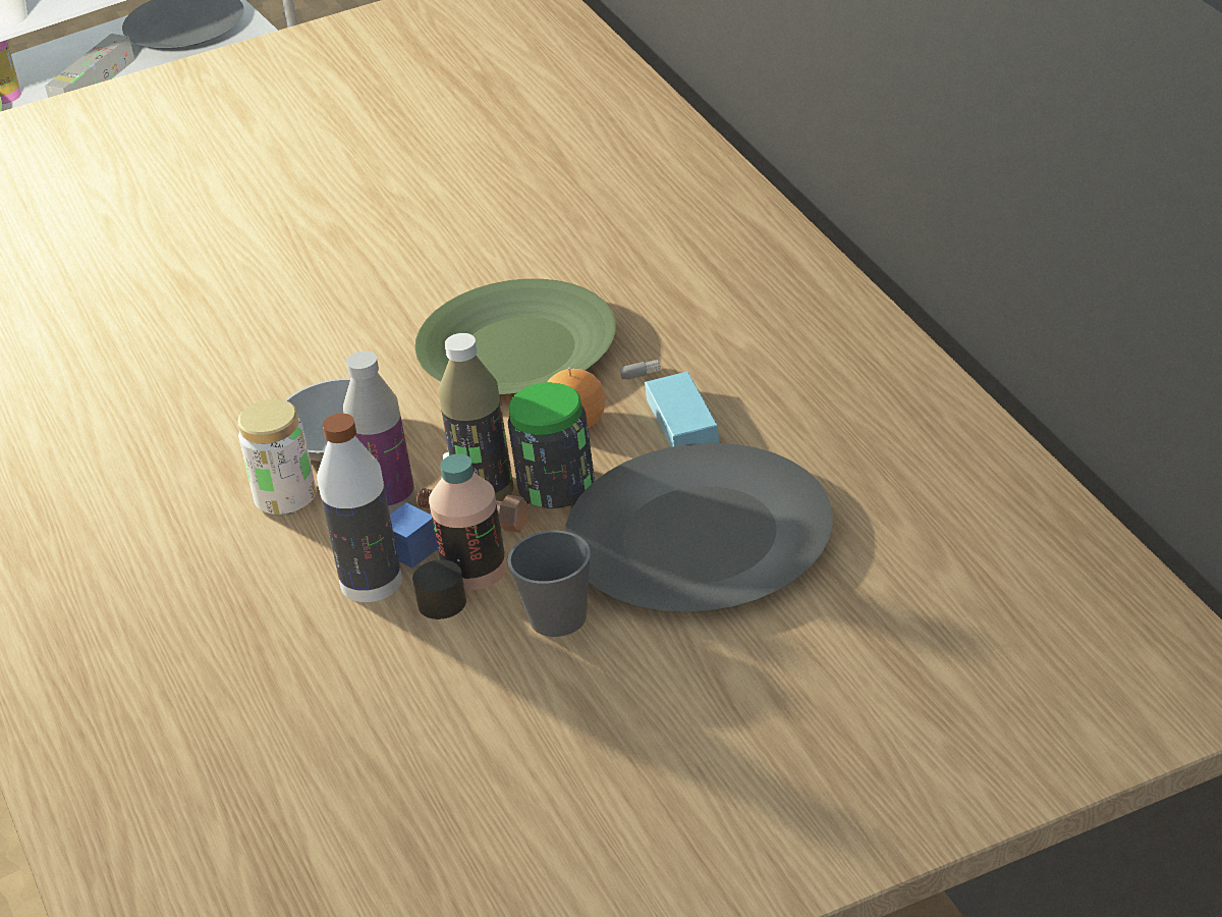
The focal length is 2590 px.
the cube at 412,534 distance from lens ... 8.3 feet.
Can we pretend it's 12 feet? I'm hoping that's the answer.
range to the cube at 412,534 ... 8.3 feet.
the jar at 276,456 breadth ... 0.2 feet.
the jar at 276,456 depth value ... 8.5 feet.
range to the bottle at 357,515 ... 8 feet.
